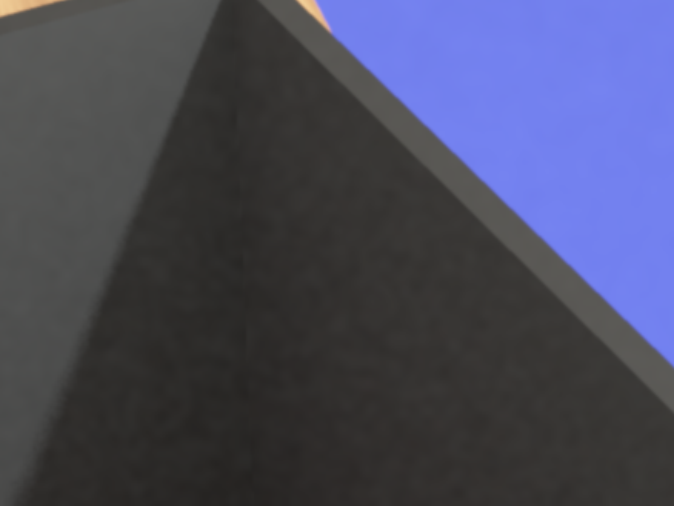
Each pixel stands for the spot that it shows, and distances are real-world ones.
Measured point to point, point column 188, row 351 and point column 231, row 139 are 5 cm apart.
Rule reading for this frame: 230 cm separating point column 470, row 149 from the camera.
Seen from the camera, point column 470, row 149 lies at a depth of 230 cm.
